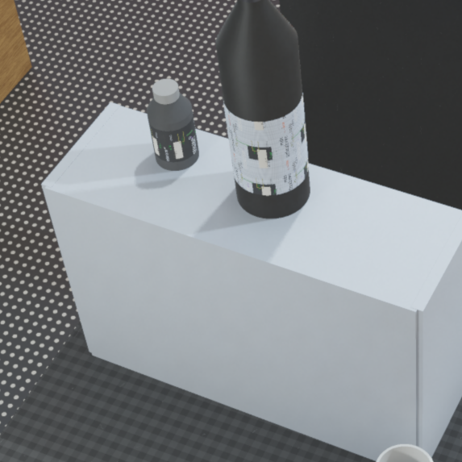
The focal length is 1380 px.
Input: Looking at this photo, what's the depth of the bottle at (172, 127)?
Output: 1.62 m
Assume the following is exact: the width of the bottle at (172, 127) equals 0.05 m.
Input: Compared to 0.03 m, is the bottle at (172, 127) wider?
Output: Yes
